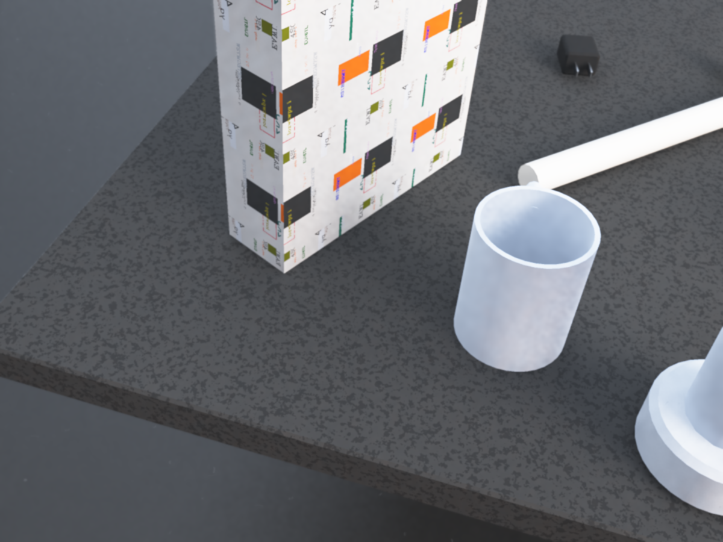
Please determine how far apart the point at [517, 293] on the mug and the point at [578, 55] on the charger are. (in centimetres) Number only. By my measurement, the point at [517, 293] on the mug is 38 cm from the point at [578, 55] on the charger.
38
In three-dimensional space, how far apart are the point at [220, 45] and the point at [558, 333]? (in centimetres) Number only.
26.5
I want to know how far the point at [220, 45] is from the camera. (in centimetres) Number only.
48.5
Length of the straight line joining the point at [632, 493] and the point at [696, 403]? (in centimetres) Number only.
6.2
